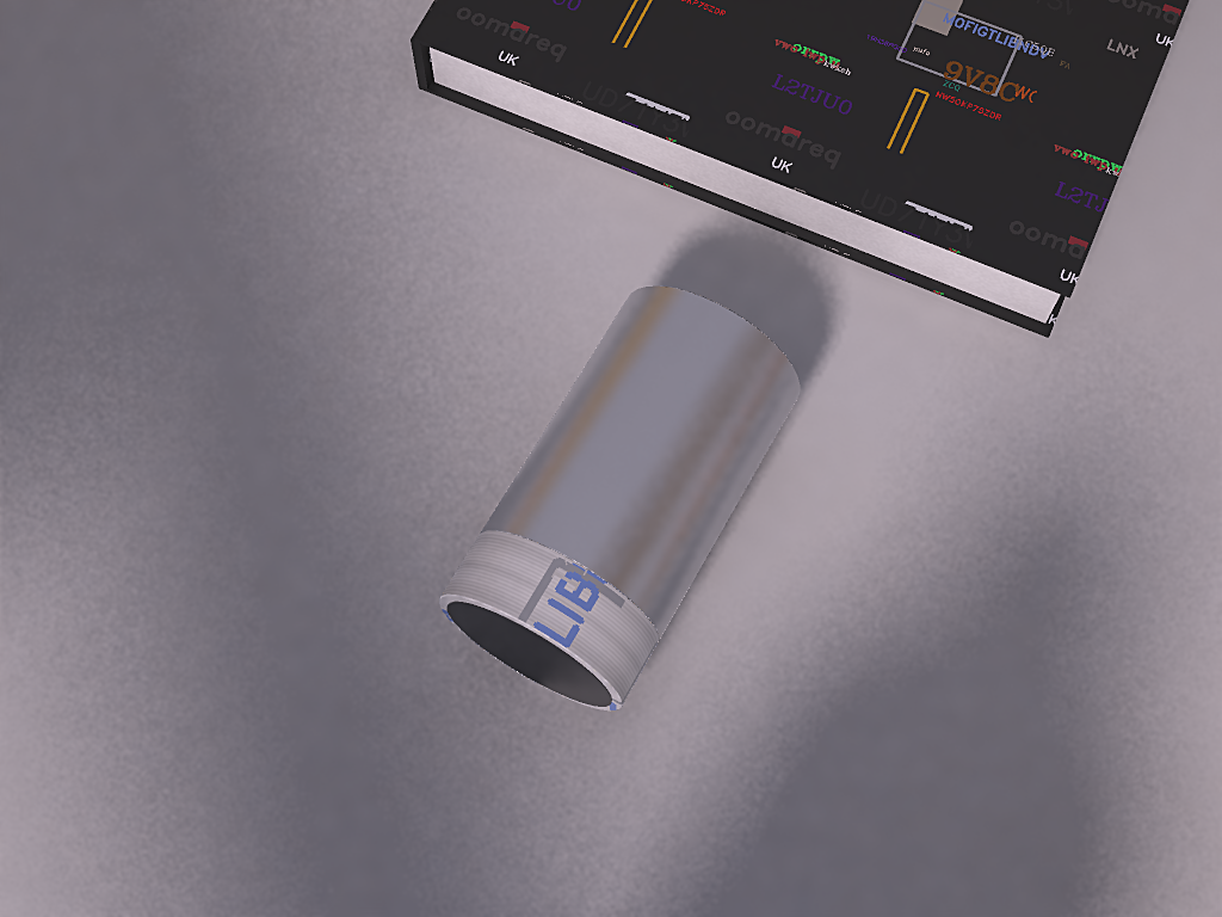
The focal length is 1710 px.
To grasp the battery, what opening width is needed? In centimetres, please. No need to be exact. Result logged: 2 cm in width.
2 cm
